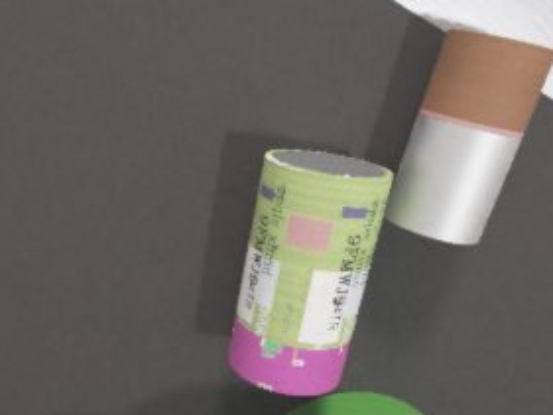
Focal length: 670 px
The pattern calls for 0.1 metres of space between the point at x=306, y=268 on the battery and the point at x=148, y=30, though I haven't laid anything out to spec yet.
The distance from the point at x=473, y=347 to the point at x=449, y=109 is 0.086 metres.
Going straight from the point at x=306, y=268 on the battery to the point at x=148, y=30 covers 0.075 metres.
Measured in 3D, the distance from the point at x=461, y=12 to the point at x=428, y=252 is 0.067 metres.
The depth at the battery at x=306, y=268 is 0.173 metres.
